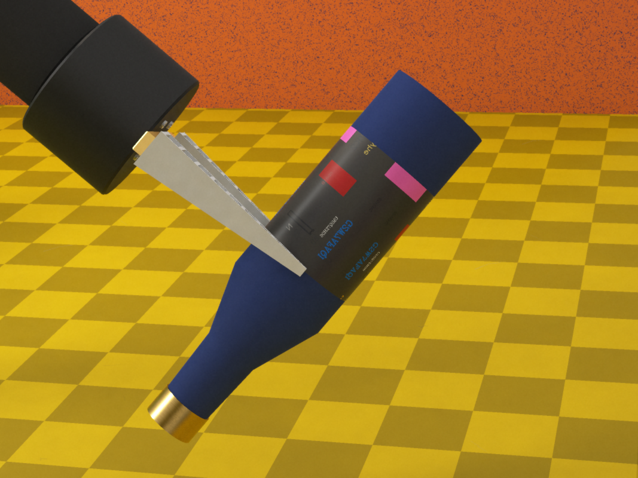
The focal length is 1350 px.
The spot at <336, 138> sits 150.4 cm from the camera.
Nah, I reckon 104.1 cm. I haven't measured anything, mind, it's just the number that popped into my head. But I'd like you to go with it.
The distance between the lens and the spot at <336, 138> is 150.4 cm.
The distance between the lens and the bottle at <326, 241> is 70.9 cm.
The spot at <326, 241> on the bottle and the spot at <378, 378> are 22.7 cm apart.
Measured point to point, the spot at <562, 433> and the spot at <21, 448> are 33.6 cm apart.
